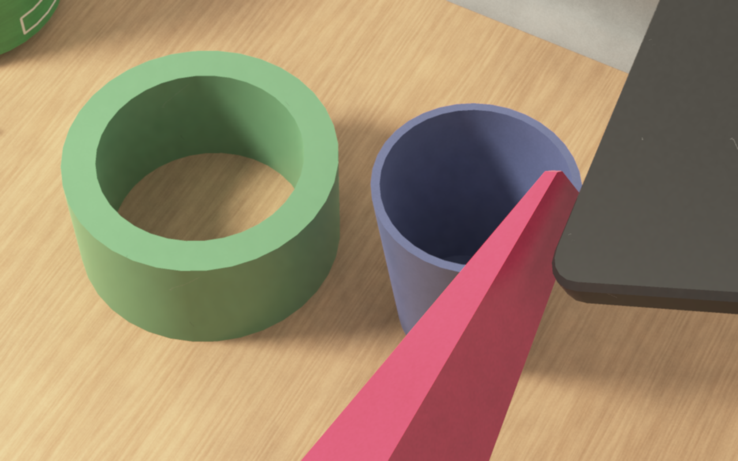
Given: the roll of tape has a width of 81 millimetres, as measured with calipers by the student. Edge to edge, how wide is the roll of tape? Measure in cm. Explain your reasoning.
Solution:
True size = 8.1 cm (given)
No estimate is needed, so the answer is 8.1 cm.
